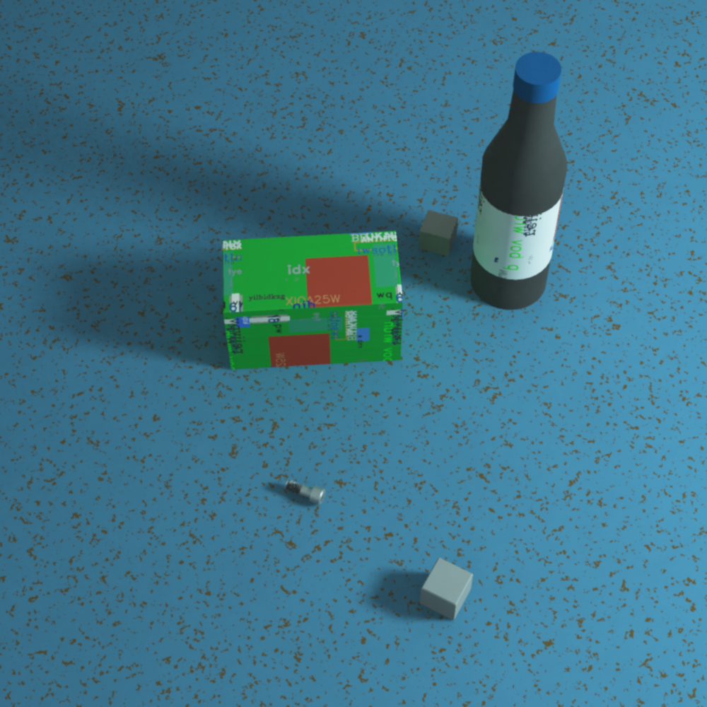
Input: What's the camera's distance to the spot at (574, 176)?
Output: The distance from the camera to the spot at (574, 176) is 46.2 inches.
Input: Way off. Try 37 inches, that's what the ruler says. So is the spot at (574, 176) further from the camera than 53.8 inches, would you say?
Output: nope
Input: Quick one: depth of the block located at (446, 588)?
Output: The z-distance from the camera to the block located at (446, 588) is 29.7 inches.
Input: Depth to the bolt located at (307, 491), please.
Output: The depth at the bolt located at (307, 491) is 31.6 inches.
